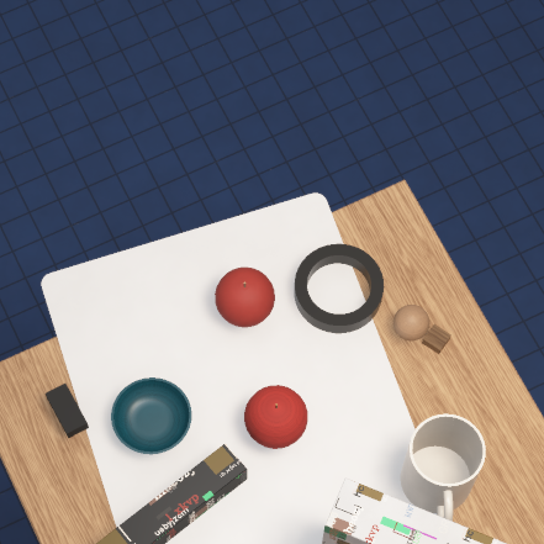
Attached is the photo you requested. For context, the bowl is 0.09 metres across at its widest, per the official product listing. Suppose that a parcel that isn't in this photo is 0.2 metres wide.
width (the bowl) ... 0.09 metres
